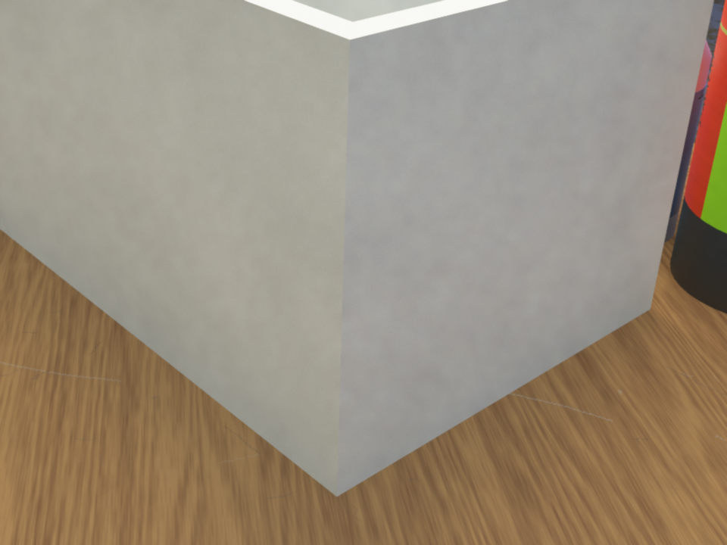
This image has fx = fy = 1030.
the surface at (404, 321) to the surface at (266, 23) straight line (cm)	11
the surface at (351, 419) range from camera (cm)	36
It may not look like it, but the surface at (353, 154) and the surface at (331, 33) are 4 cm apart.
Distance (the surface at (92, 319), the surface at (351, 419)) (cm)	18
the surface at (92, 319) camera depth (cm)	52
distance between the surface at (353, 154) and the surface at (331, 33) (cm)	4
